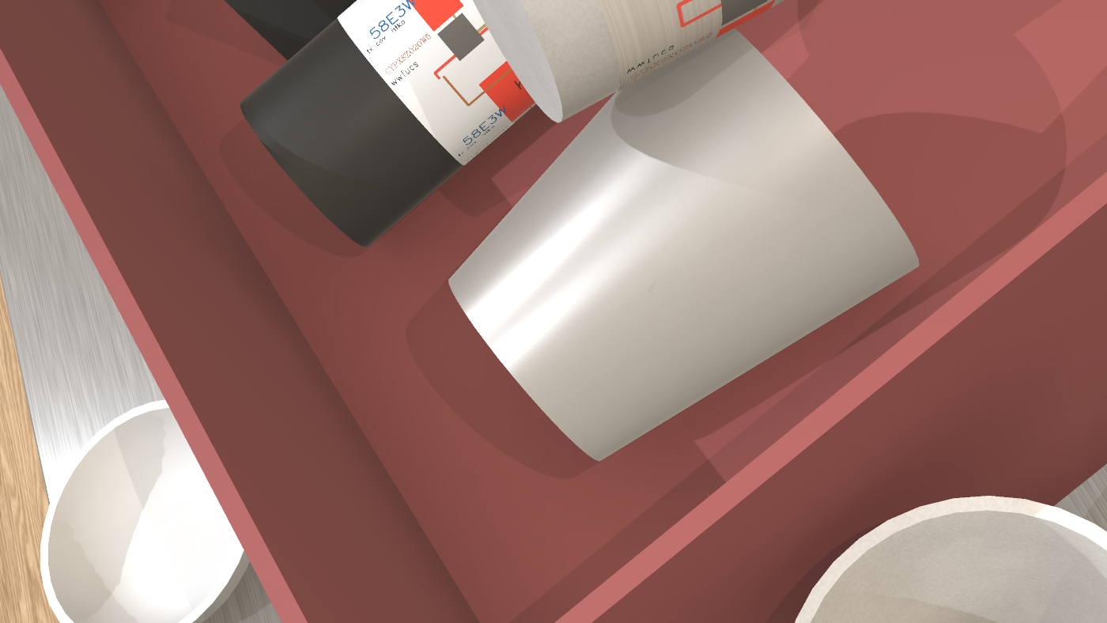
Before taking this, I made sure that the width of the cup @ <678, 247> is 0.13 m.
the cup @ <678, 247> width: 0.13 m
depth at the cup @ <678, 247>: 0.51 m
